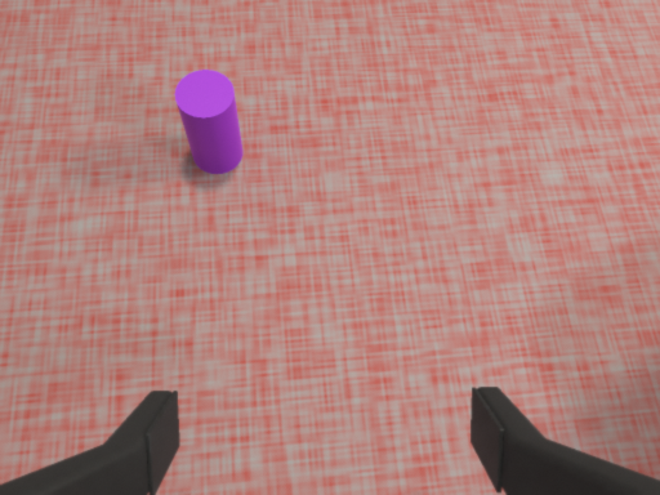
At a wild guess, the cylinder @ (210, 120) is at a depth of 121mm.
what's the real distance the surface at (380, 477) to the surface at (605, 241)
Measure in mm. 152mm
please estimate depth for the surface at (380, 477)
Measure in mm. 230mm
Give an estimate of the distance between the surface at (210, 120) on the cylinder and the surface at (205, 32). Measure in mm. 97mm
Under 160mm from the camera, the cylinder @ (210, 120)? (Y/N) N
